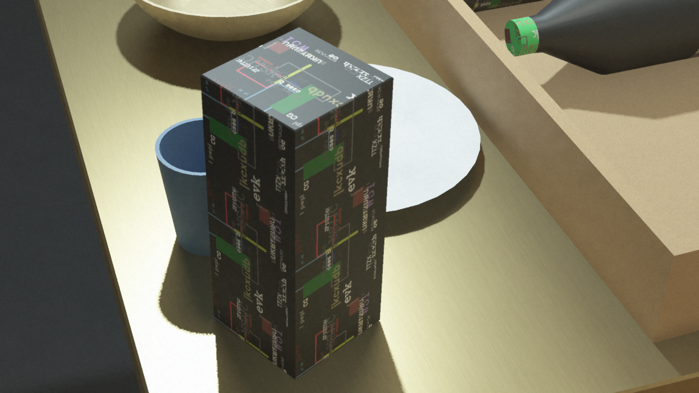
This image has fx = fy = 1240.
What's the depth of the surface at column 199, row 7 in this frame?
44.4in
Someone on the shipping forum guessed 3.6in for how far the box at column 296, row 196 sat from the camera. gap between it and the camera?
26.9in
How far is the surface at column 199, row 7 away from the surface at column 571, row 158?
16.5in
